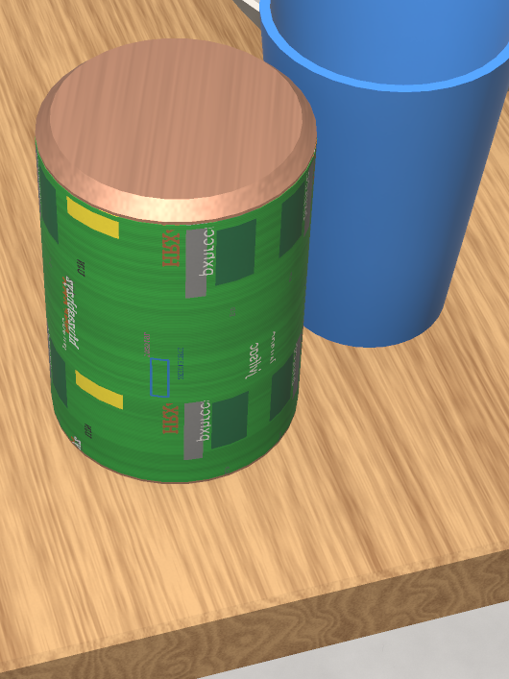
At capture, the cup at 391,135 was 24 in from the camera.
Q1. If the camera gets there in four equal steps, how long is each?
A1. 6 in.

